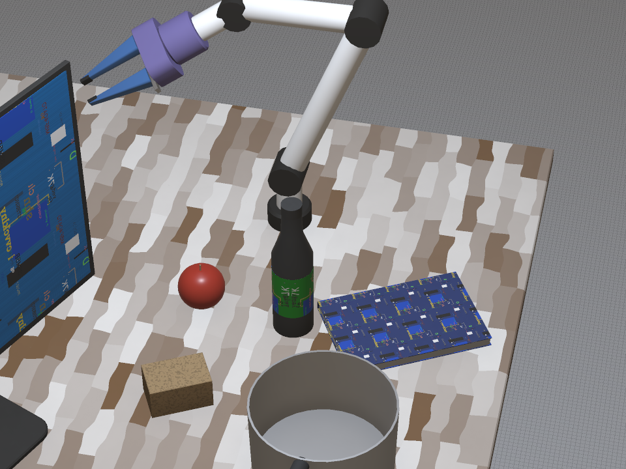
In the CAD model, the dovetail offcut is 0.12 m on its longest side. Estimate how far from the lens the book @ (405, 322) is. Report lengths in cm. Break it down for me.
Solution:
Real size ≈ 22.1 cm
Edge pixels: (331, 339), (475, 308)
Size in the image = √((475 - 331)² + (339 - 308)²) = 147 px
Focal length ≈ 1730 px
Depth = focal length · real size / size in the image = 1730 · 22.1 / 147 = 260.1 cm
